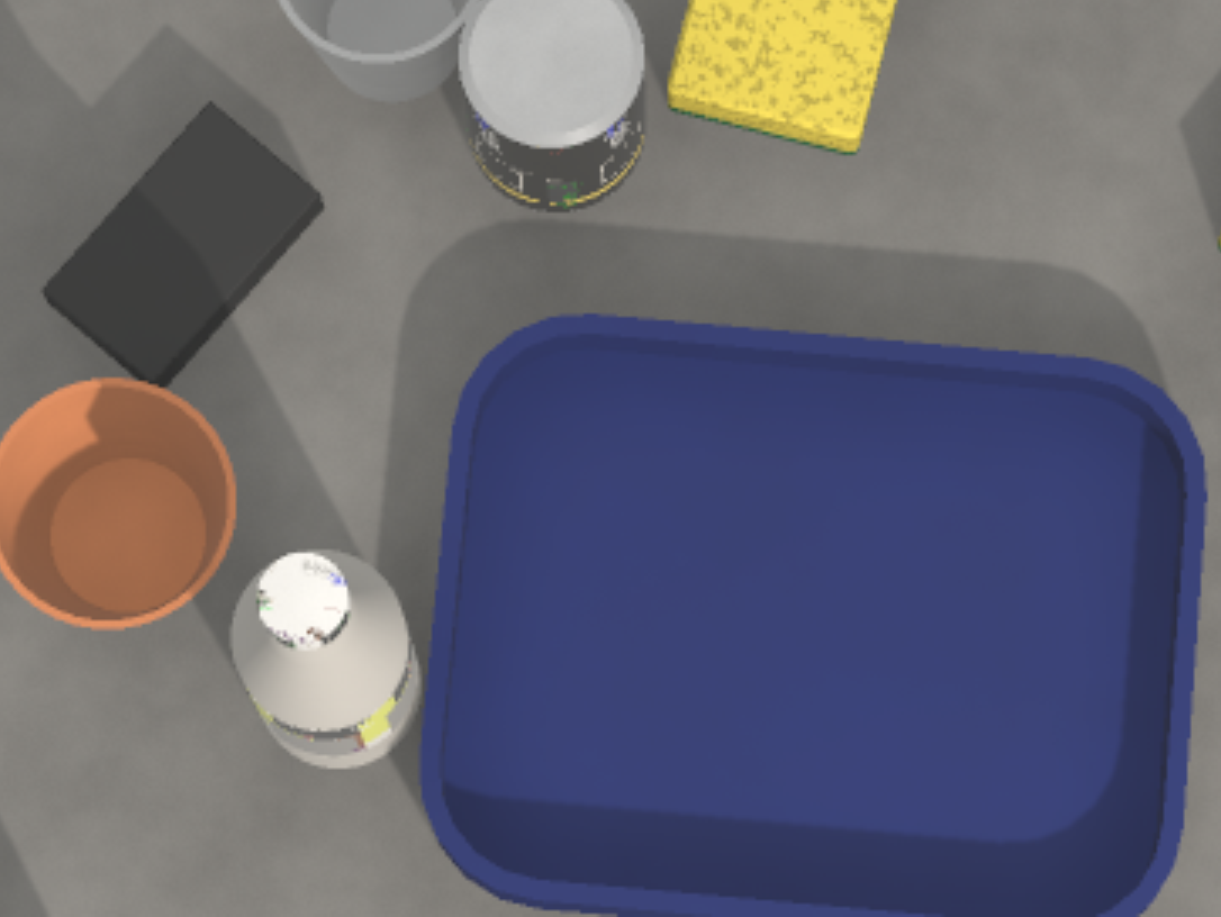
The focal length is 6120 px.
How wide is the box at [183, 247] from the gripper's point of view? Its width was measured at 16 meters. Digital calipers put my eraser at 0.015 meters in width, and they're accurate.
Roughly 0.06 meters. The 16 meters figure must have the wrong number or unit.
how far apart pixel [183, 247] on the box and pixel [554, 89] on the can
They're about 0.17 meters apart.
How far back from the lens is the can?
I'd say 2.16 meters.
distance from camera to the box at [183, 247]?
Roughly 2.24 meters from the viewpoint.
